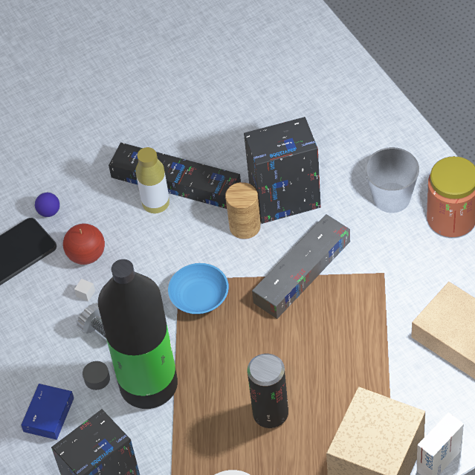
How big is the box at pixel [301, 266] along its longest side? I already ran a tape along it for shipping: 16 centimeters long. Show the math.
Physical size ≈ 16.0 cm (as stated)
Answer: 16.0 cm
